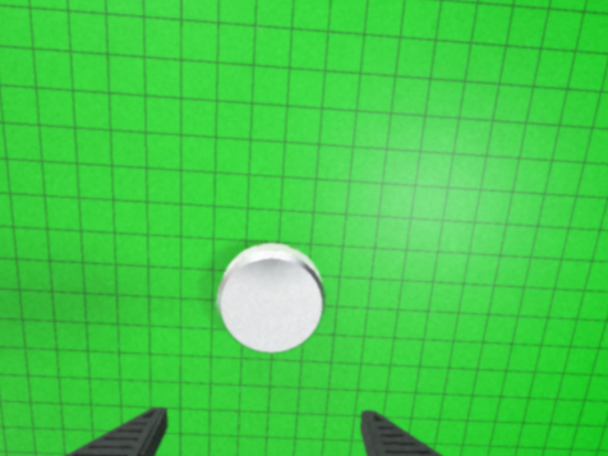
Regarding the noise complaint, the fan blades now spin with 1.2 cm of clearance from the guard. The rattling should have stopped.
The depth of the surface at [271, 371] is 33.2 cm.
